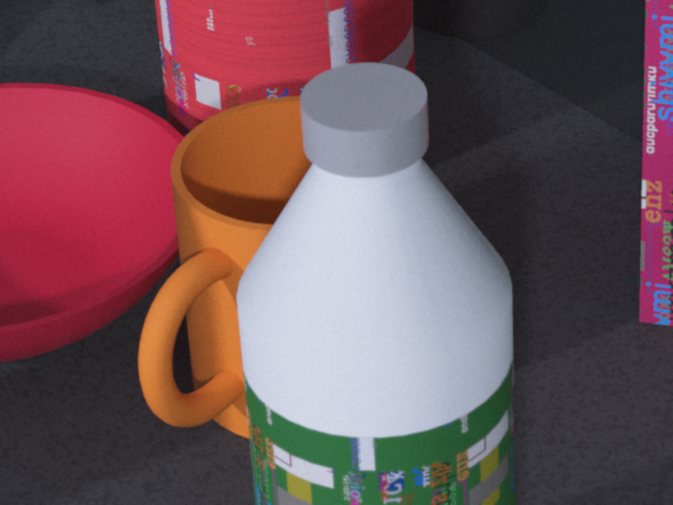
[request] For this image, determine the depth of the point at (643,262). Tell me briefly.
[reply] Estimated at 83.4 cm.
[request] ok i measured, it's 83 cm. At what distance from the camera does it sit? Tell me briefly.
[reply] No need to estimate: it's 83 cm.
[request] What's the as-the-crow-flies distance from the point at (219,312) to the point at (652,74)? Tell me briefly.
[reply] 14.8 cm
